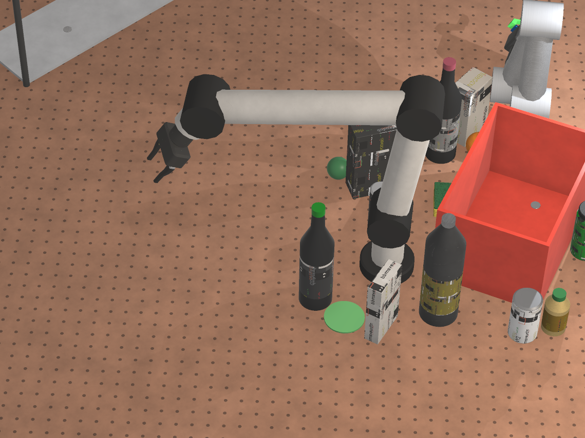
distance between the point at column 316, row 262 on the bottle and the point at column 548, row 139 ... 67 cm
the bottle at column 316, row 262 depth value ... 400 cm
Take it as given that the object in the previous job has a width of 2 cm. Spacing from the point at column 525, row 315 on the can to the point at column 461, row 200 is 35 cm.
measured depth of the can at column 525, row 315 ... 384 cm
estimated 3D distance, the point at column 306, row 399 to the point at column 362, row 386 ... 12 cm
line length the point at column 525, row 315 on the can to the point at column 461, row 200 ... 35 cm
